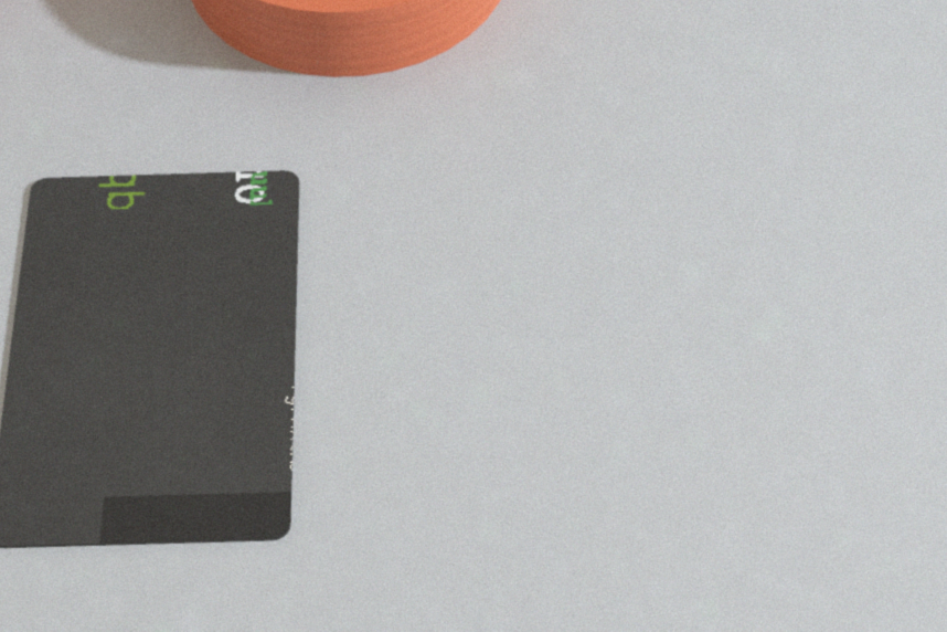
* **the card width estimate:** 5 centimeters
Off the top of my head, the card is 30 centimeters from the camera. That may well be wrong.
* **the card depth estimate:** 42 centimeters
